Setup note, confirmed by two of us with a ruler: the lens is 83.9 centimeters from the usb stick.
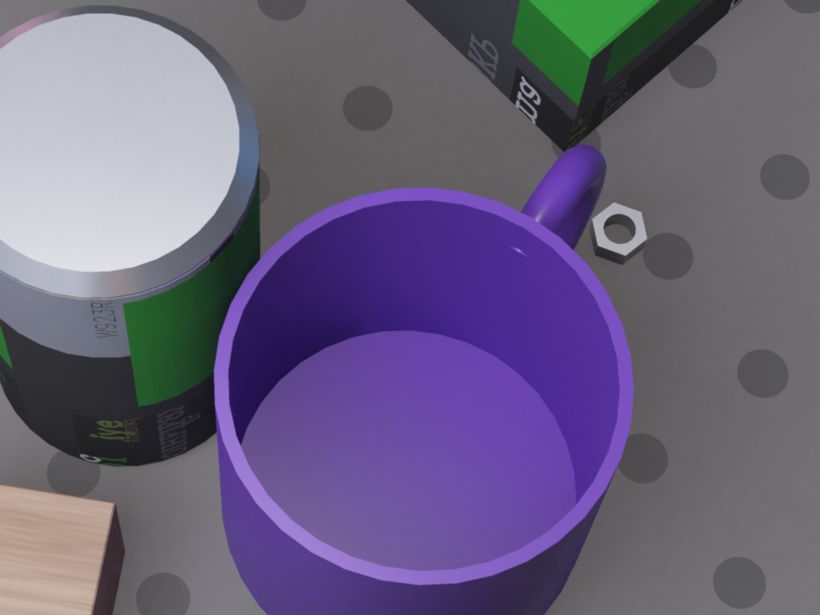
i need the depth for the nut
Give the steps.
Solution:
Physical size ~ 1.5 cm
Endpoints: (591, 224), (645, 243)
Apparent size = sqrt((645 - 591)**2 + (243 - 224)**2) = 57 px
Focal length ~ 2510 px
Distance = focal length * physical size / apparent size = 2510 * 1.5 / 57 = 66.1 cm
